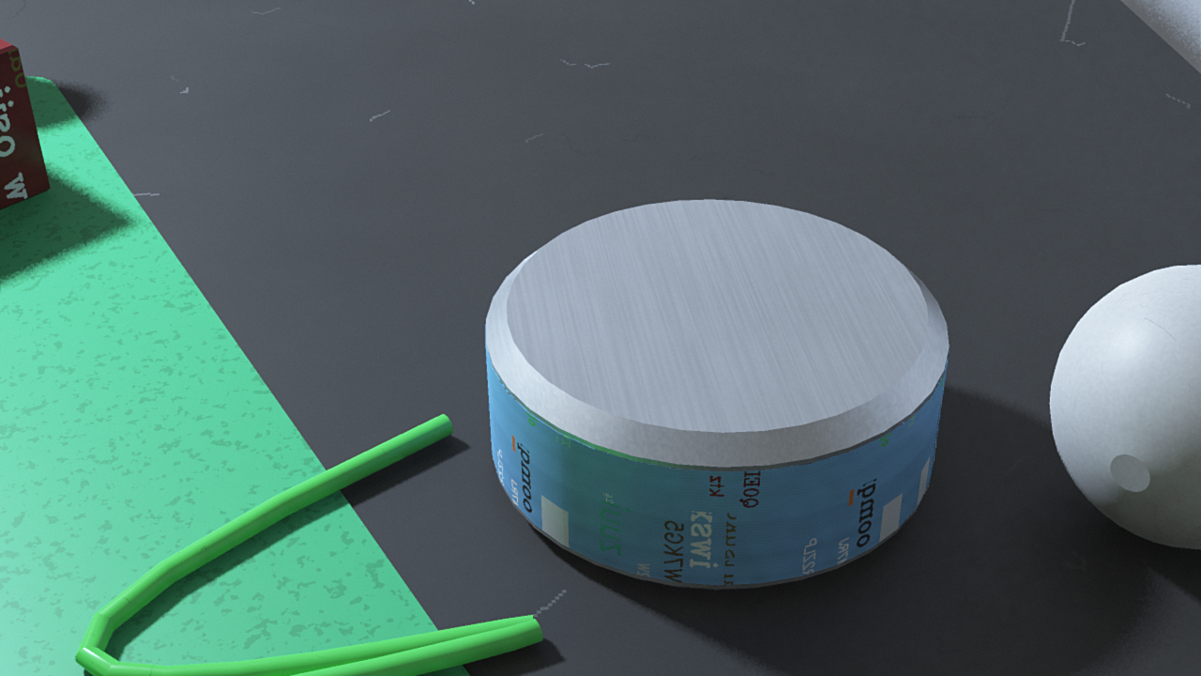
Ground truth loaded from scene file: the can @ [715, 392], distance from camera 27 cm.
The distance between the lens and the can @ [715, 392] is 27 cm.
